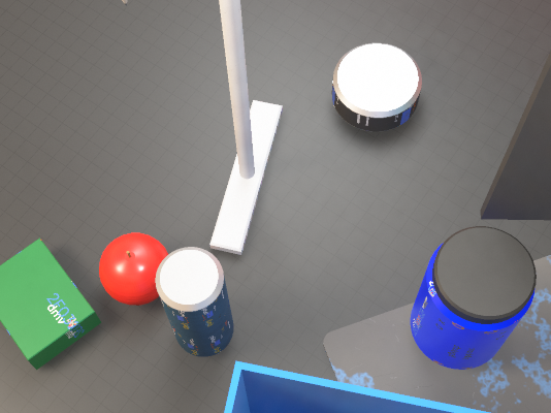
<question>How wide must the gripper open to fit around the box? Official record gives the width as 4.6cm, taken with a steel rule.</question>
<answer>4.6cm</answer>
